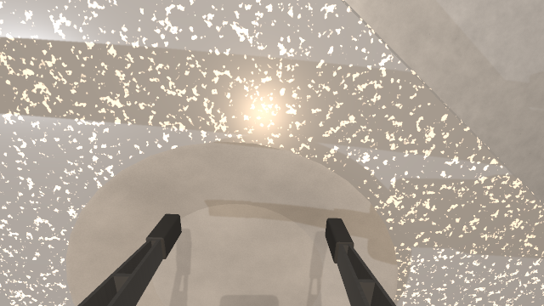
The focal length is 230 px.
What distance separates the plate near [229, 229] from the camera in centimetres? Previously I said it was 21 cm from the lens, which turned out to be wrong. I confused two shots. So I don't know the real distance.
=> 18 centimeters
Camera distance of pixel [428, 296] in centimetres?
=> 21 centimeters
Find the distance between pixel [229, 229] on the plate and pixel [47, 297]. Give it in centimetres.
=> 17.9 centimeters
